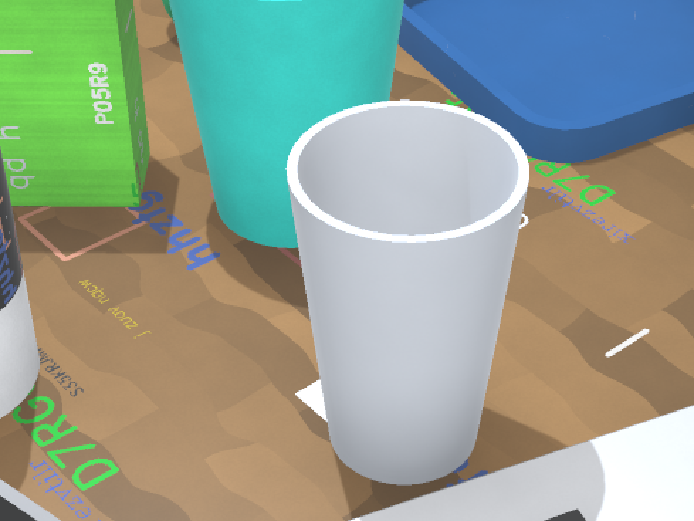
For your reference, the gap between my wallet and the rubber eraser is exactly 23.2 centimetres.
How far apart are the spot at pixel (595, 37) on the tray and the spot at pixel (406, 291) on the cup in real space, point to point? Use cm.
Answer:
about 29.3 centimetres
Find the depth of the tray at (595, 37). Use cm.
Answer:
about 67.4 centimetres
